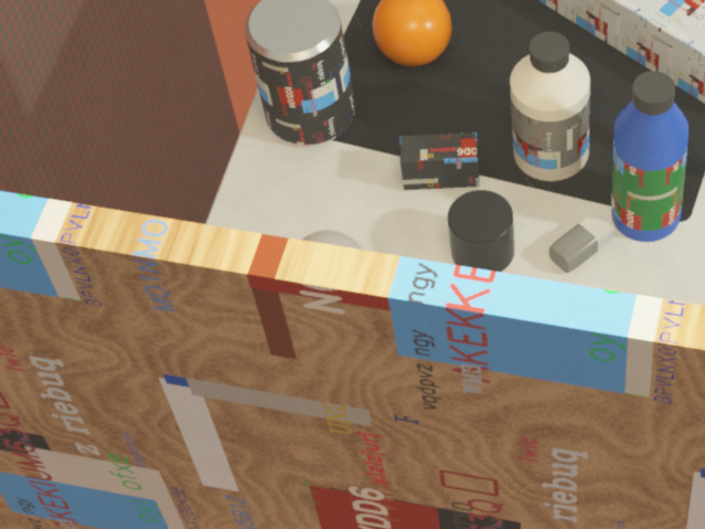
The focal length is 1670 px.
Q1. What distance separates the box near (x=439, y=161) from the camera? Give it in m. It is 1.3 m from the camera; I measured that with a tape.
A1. 1.3

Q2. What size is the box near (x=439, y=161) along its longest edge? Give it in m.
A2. 0.06

